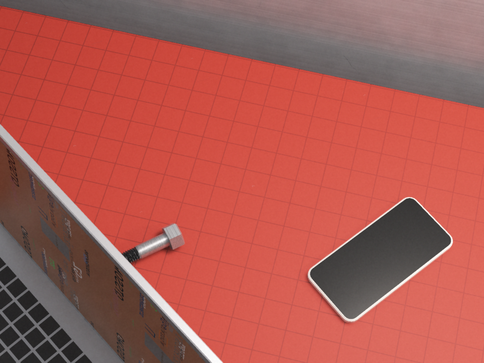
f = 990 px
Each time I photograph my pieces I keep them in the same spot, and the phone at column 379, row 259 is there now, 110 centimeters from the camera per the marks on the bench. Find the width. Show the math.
Depth ≈ 110.0 cm (as stated)
Edge pixels: (359, 232), (401, 286)
Size in the image = √((401 - 359)² + (286 - 232)²) = 68 px
Physical size = depth × size in the image / focal length = 110.0 × 68 / 990 = 7.6 cm
